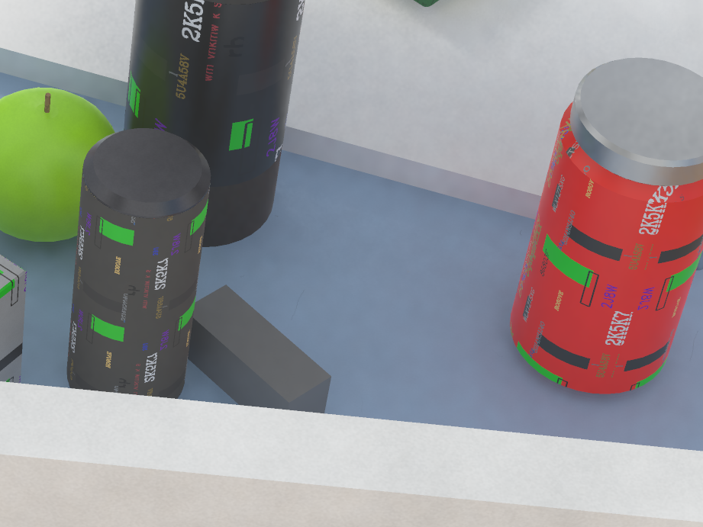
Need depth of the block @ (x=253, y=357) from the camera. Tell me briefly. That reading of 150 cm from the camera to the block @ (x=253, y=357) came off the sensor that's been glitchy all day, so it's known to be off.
Maybe 110.4 cm.
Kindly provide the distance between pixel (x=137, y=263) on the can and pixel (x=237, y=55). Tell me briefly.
~12.4 cm
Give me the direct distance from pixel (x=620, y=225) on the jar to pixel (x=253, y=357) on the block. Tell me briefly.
The distance is about 17.3 cm.
